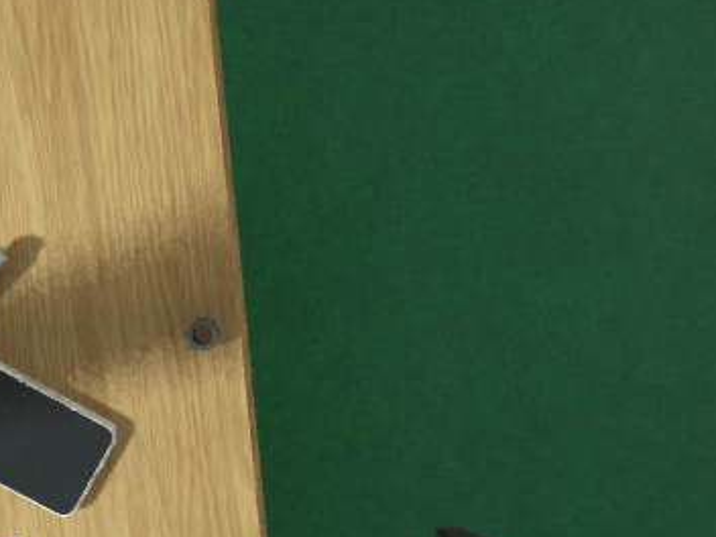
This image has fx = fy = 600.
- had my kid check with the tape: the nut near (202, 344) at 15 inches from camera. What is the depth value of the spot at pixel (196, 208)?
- 15 inches.
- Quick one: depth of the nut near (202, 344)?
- The camera is 15 inches from the nut near (202, 344).
